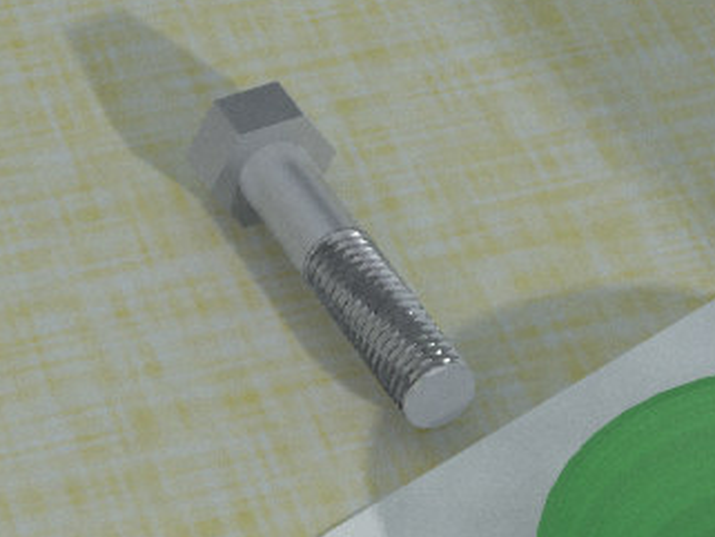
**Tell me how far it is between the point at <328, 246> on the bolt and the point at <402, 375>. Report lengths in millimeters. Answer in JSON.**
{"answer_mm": 48}

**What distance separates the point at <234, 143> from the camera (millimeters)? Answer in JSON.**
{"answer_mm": 922}

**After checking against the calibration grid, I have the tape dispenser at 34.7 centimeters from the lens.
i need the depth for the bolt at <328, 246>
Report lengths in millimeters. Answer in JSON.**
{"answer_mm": 901}

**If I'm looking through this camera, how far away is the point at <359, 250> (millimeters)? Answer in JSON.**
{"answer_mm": 898}

